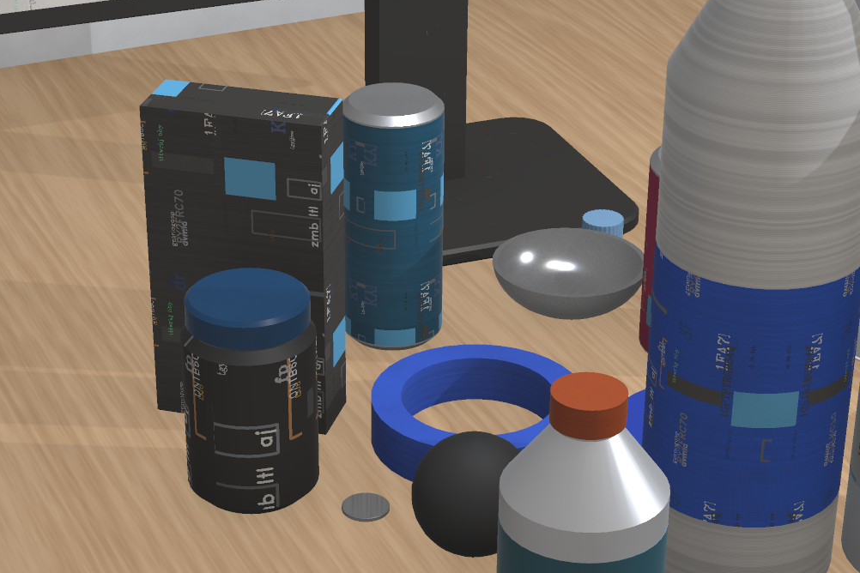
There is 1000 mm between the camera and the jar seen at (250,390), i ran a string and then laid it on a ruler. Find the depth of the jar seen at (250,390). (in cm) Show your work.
Depth = 100.0 cm (given)
So the depth is 100.0 cm.
